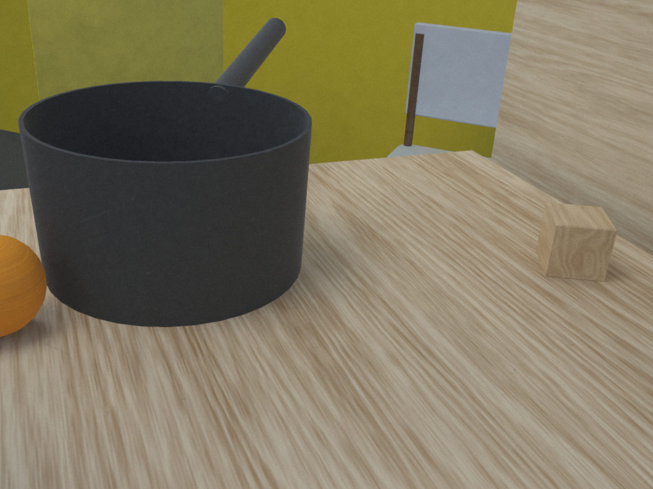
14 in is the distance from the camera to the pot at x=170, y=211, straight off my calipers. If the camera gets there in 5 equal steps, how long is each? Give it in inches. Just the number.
2.8
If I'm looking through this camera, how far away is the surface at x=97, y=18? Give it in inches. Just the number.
57.6
